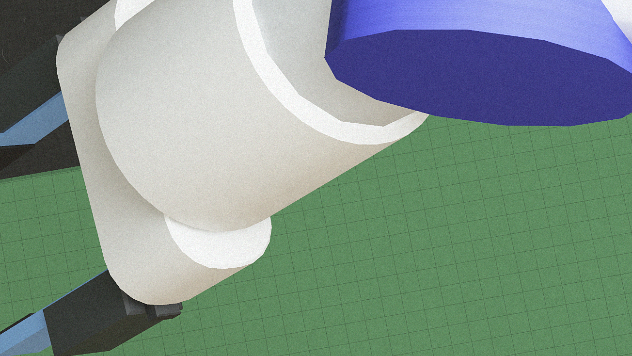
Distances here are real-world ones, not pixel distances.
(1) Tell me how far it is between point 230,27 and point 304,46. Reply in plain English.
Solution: The vector from point 230,27 to point 304,46 has a length of 1 inch.
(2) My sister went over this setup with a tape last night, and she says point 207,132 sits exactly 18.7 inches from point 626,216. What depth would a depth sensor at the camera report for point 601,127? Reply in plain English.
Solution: The depth at point 601,127 is 48 inches.
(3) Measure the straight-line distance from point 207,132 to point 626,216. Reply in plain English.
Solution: Between point 207,132 and point 626,216, the distance is 18.7 inches.
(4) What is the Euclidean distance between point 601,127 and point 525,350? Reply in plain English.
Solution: In the real scene, point 601,127 and point 525,350 are separated by 4.1 inches, point to point.
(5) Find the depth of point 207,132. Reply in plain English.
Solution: The z-distance from the camera to point 207,132 is 30.1 inches.
